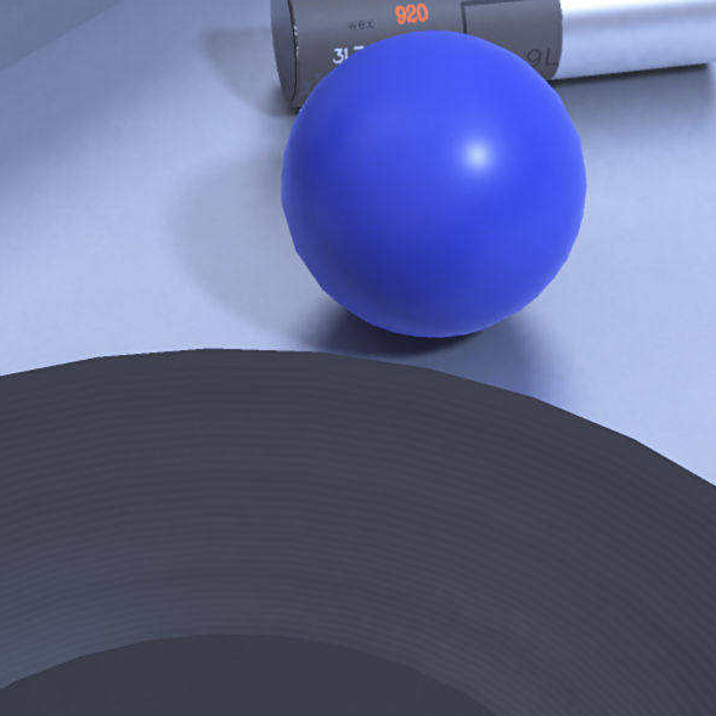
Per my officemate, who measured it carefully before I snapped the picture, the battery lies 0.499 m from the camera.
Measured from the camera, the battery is 0.499 m away.
